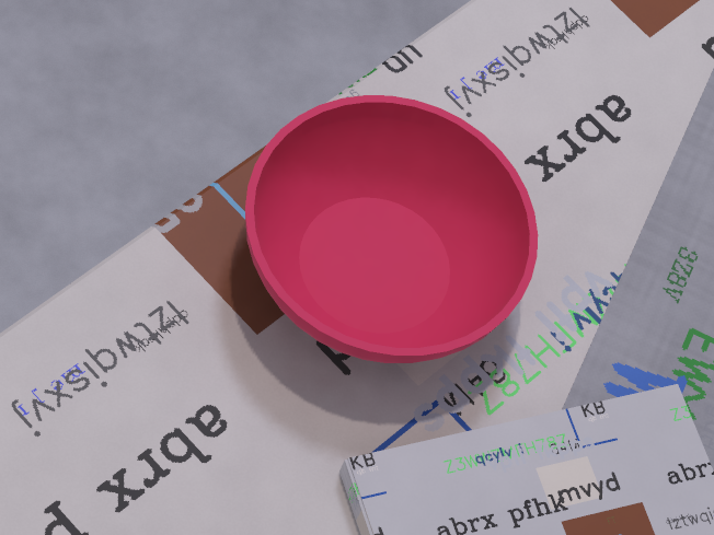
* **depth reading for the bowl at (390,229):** 837 mm
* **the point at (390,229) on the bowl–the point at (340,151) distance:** 34 mm
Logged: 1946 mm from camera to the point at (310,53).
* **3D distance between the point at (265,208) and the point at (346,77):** 1137 mm
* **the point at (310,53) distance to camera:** 1946 mm
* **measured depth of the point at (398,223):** 839 mm
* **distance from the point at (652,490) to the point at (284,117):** 1141 mm
